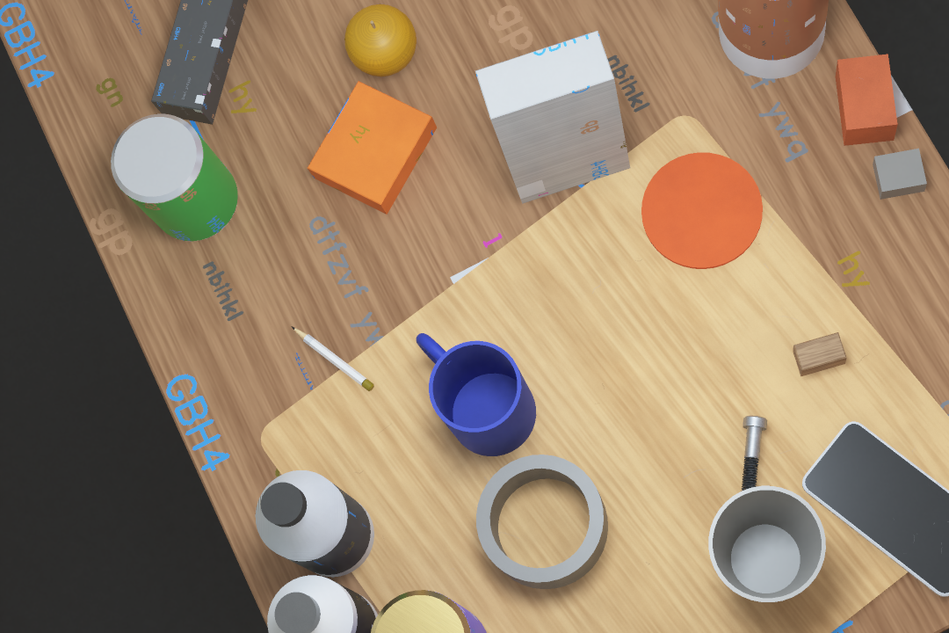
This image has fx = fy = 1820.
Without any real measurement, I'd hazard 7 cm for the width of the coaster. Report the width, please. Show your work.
Depth ≈ 147.3 cm
Endpoints: (641, 210), (762, 210)
Apparent size = 762 - 641 = 121 px
True size = depth × apparent size / focal length = 147.3 × 121 / 1820 = 9.8 cm
